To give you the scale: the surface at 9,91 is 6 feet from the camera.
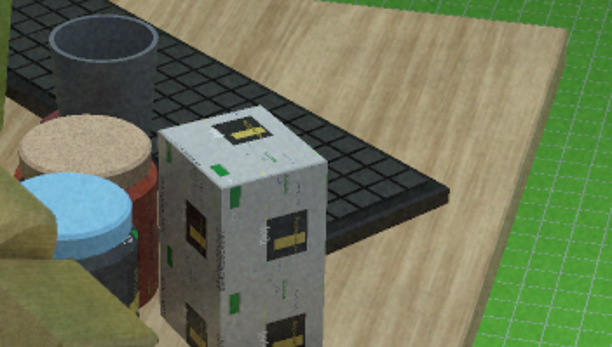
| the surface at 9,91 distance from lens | 6 feet |
